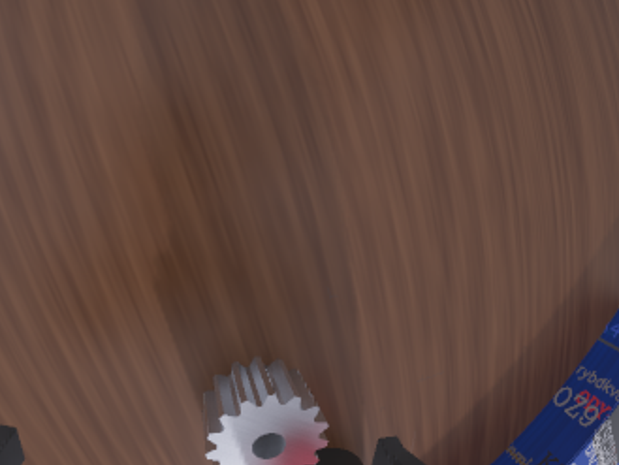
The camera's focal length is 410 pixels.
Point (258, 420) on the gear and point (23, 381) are 0.08 m apart.
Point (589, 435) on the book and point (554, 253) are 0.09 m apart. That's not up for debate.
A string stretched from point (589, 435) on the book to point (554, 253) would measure 0.09 m.
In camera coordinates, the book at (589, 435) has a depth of 0.15 m.
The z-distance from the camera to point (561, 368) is 0.18 m.
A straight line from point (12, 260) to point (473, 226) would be 0.15 m long.
